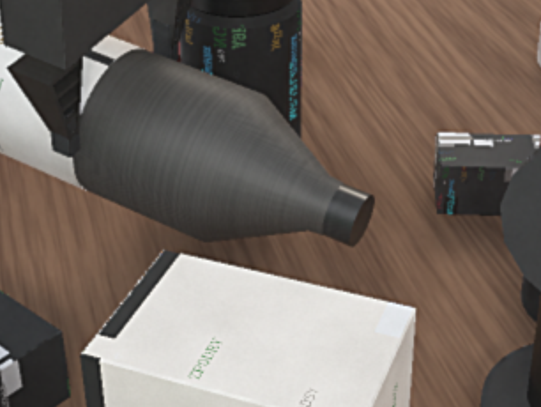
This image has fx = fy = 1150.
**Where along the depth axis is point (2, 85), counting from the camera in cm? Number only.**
63.9

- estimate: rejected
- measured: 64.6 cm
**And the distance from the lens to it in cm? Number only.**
64.6

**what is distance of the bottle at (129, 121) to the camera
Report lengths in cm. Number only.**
61.8

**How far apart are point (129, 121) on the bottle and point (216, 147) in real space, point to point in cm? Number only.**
5.2

